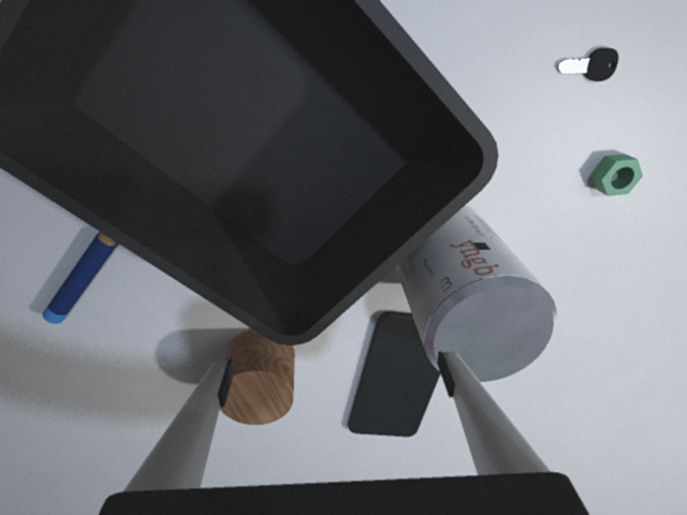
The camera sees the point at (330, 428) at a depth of 42 centimeters.
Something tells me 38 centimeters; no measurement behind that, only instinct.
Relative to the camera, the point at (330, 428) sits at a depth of 42 centimeters.
